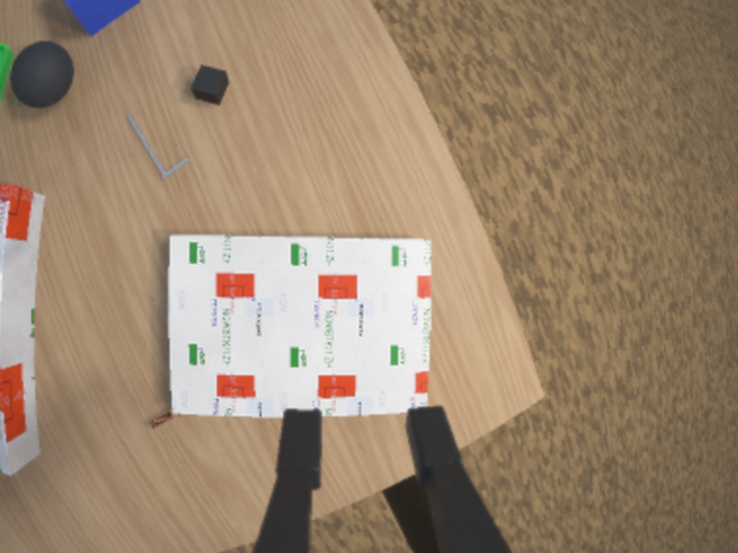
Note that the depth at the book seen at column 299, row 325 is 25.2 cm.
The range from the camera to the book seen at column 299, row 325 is 25.2 cm.
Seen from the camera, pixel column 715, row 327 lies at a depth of 136.1 cm.
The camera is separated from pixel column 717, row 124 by 138.8 cm.
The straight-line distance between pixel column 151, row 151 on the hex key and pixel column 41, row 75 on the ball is 9.6 cm.
